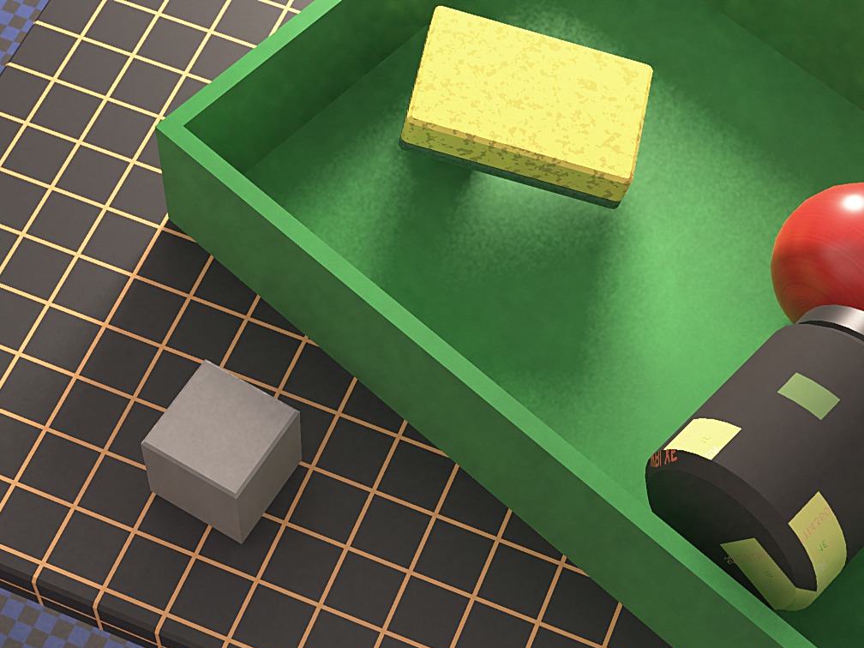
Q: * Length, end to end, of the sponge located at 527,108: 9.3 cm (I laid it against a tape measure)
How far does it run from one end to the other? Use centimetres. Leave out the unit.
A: 9.3
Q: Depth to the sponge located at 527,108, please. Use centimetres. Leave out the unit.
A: 73
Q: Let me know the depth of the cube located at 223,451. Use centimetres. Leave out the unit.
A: 66.8
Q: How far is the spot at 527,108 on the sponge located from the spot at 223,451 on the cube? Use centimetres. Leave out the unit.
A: 18.9
